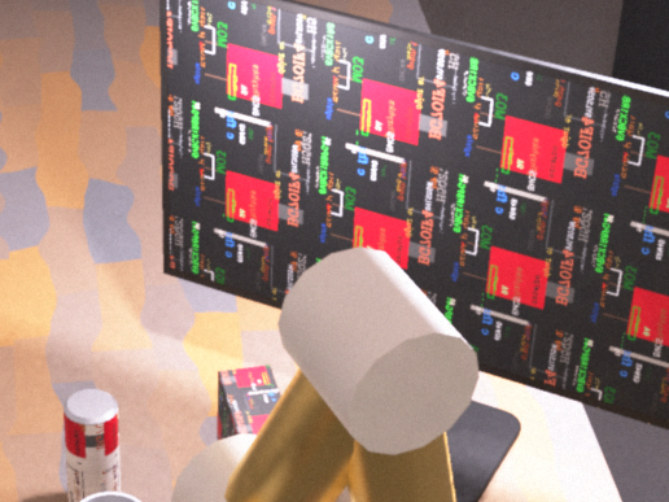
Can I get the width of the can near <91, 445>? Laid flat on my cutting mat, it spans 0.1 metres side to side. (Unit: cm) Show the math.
Physical size: about 10.0 cm (given)
So the width is 10.0 cm.
